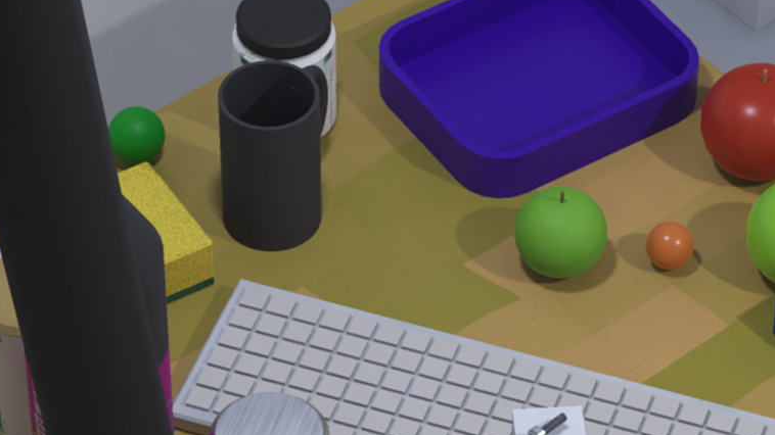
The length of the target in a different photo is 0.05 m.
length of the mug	0.13 m
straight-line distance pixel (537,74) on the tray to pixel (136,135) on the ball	0.29 m
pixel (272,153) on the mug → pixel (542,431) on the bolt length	0.37 m
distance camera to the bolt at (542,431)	2.38 m
